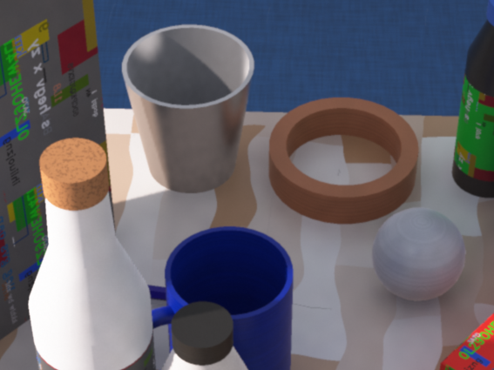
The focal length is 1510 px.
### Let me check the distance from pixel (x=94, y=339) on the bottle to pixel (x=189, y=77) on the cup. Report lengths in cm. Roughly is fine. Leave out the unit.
33

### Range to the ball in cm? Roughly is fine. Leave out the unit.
89

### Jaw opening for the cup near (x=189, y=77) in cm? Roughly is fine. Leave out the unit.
8

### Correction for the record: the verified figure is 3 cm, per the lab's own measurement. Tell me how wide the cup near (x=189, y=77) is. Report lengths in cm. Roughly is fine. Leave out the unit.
3

